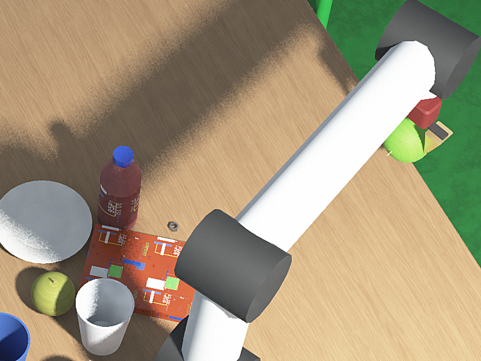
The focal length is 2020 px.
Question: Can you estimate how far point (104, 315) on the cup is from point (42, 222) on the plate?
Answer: 0.19m

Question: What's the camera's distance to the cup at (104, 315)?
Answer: 2.96m

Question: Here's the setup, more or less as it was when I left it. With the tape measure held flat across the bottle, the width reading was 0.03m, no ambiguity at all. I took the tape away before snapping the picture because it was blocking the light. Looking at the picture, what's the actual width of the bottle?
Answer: 0.03m

